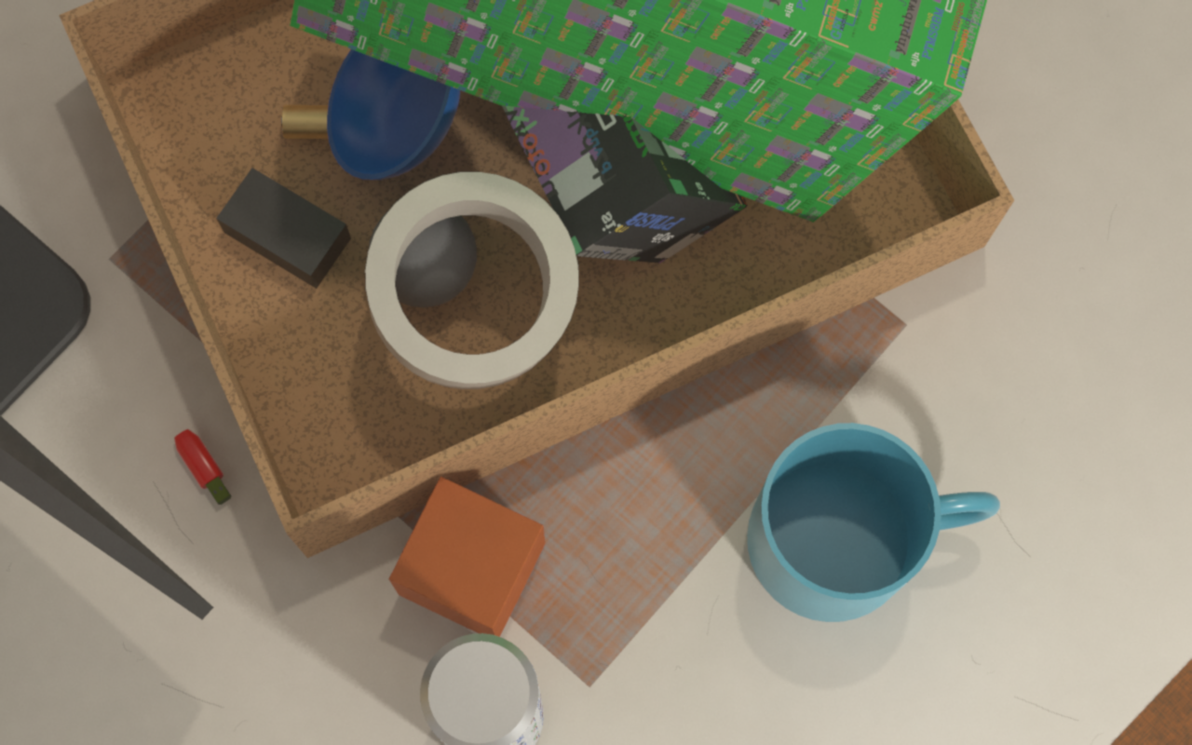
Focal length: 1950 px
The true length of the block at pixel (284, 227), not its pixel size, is 6.4 centimetres.
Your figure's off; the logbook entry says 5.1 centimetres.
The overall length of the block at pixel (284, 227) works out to 5.1 centimetres.
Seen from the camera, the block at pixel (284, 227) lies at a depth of 81.6 centimetres.
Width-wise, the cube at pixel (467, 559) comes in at 4.8 centimetres.
